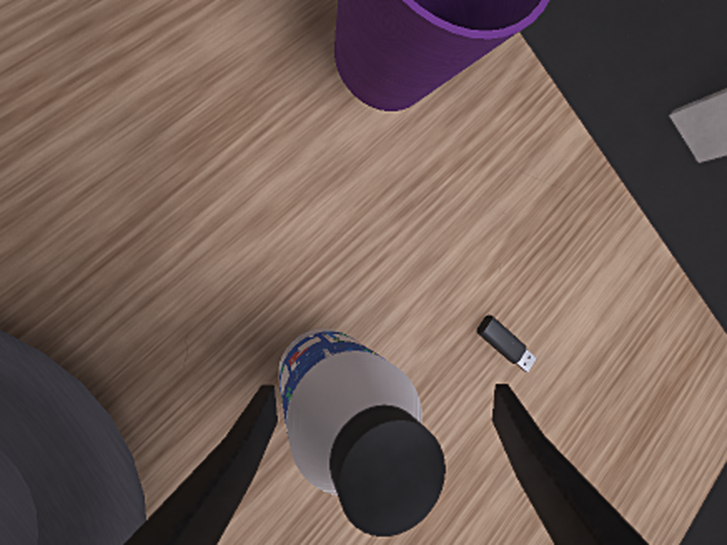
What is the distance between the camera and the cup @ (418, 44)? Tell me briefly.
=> I'd estimate 14.7 cm.
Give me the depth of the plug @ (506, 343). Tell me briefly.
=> I'd say 23.6 cm.
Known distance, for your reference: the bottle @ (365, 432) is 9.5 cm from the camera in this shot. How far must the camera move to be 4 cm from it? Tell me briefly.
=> That would be 5.5 cm.
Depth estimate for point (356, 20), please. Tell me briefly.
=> The camera is 16 cm from point (356, 20).
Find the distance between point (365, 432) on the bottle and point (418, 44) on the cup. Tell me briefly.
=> It comes to 14.3 cm.
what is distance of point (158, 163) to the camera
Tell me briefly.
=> 19.3 cm from the camera.
